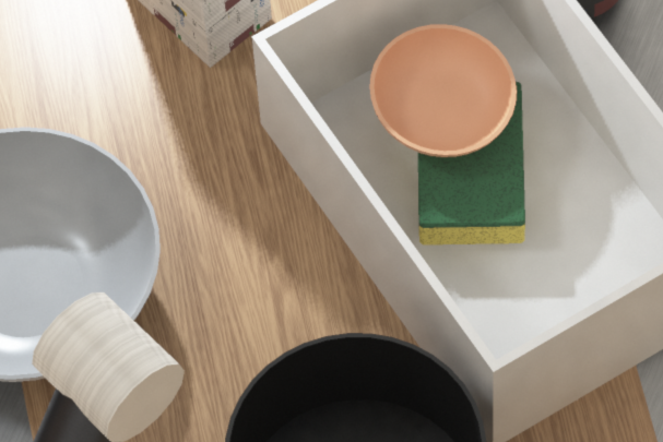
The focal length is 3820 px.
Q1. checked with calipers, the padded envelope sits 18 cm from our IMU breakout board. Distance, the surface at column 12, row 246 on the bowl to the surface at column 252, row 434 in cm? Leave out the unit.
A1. 24

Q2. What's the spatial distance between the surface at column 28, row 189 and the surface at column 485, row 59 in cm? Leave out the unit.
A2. 33

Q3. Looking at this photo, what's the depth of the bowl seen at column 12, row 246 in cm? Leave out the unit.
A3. 265

